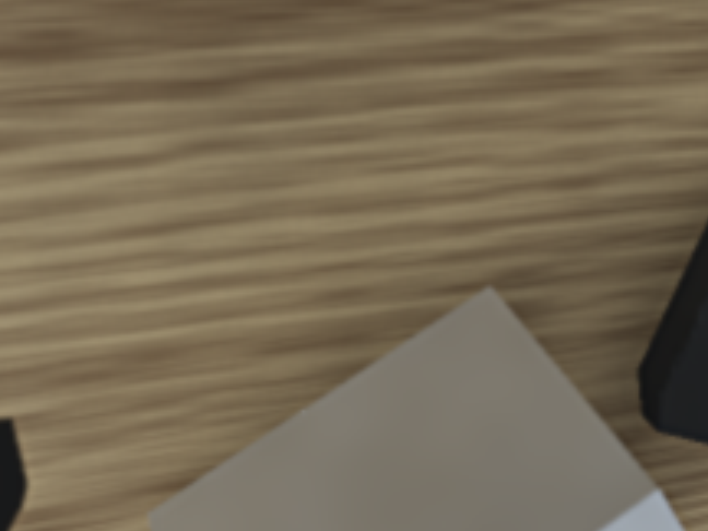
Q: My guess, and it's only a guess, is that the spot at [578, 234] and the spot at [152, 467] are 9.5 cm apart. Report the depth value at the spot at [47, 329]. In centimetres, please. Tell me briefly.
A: 15.6 cm.
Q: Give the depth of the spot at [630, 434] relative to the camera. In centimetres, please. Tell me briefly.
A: Somewhere near 18.2 cm.
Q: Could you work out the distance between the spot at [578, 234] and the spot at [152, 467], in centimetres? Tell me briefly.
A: They're about 6.3 cm apart.
